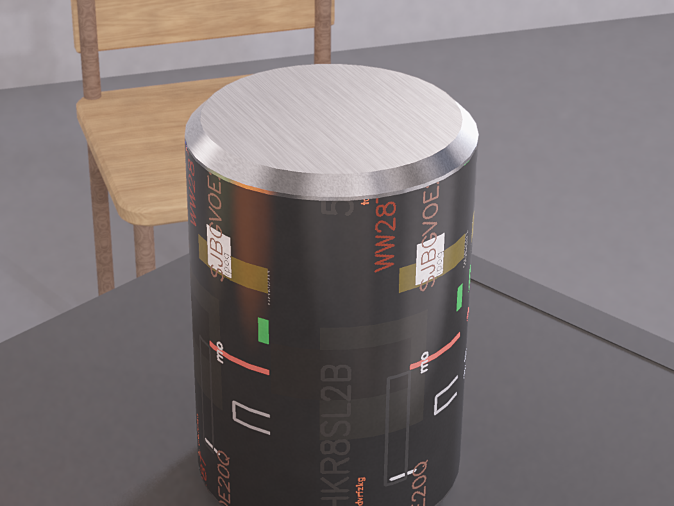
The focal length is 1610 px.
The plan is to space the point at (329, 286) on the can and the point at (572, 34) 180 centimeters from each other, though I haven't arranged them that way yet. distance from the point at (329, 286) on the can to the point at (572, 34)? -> Straight-line distance, the point at (329, 286) on the can to the point at (572, 34): 373.9 centimeters.
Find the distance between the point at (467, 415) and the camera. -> The z-distance from the camera to the point at (467, 415) is 48.4 centimeters.
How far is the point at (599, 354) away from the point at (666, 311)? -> From the point at (599, 354) to the point at (666, 311) it is 242.3 centimeters.
